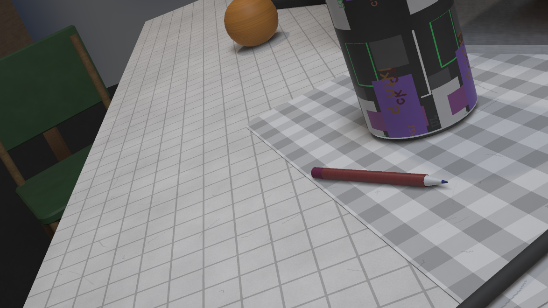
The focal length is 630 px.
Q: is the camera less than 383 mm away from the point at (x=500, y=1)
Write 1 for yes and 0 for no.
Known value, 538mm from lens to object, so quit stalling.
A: 0
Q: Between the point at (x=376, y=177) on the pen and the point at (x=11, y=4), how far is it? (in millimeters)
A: About 5608 mm.
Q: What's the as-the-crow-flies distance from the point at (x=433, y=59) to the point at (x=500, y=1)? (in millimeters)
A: About 216 mm.
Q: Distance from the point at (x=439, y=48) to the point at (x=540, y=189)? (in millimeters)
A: About 104 mm.
